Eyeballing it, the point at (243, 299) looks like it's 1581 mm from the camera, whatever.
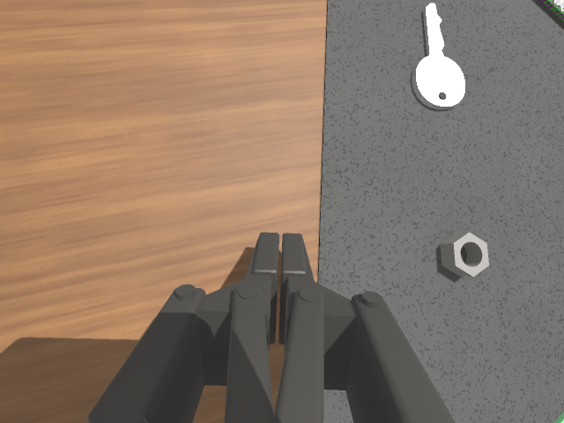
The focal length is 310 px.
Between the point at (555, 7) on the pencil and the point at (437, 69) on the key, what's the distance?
roughly 85 mm
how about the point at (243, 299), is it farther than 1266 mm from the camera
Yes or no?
no
